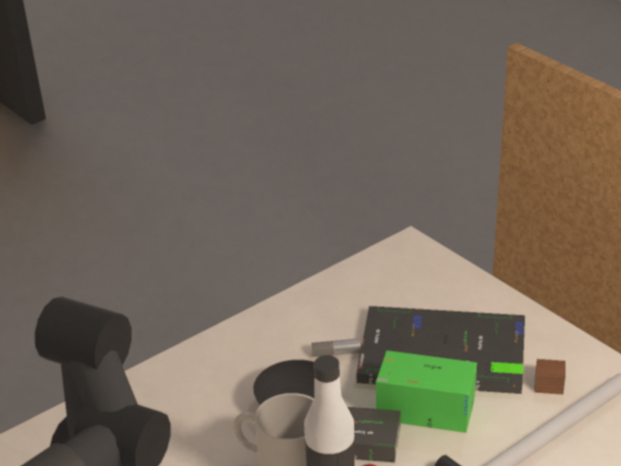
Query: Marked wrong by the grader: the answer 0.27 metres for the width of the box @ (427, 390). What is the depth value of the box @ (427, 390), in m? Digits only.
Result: 1.72
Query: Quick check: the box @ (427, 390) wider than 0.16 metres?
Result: No
